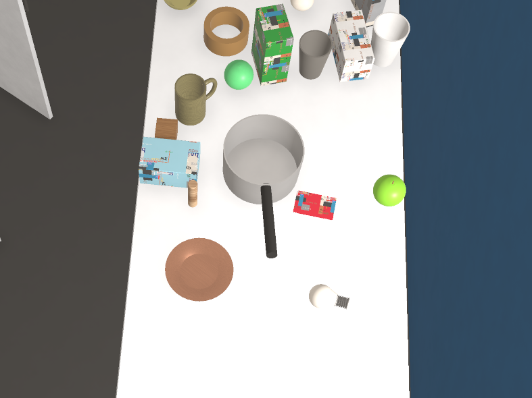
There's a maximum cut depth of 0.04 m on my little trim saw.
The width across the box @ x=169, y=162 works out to 0.12 m.
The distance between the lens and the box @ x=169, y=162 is 1.87 m.
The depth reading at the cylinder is 1.84 m.
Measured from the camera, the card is 1.9 m away.
